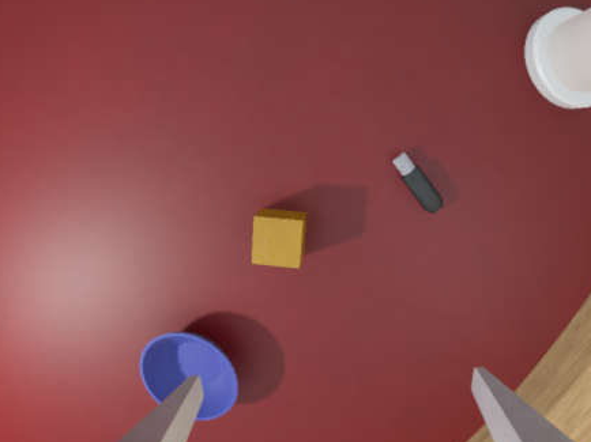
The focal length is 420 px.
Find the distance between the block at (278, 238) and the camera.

approximately 316mm

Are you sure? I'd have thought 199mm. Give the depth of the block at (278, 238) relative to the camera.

approximately 316mm

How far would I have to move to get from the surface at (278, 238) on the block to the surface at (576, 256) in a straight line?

approximately 276mm

